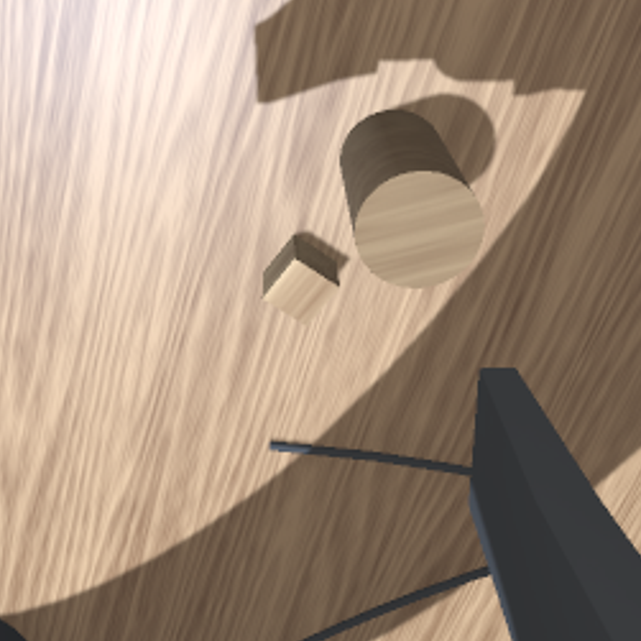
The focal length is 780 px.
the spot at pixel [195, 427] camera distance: 31.9 cm
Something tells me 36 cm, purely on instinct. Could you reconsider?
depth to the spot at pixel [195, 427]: 31.9 cm
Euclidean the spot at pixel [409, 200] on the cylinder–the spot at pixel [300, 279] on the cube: 6.5 cm
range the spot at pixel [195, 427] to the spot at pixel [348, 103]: 14.4 cm
